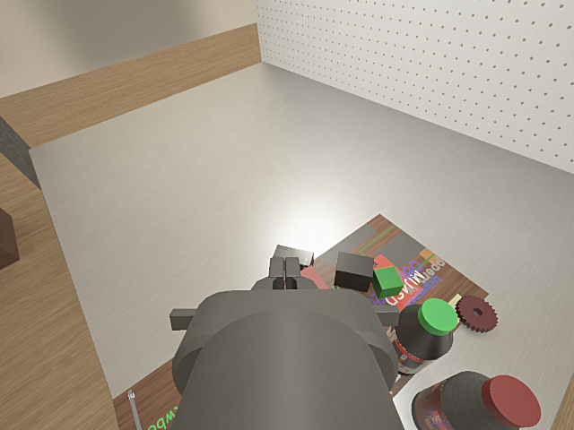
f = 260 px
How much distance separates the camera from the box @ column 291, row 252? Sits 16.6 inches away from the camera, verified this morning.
16.6 inches

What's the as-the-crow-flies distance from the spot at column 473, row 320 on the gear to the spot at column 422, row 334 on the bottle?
~6.4 inches

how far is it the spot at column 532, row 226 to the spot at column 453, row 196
~5.2 inches

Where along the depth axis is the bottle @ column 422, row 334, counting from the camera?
~10 inches

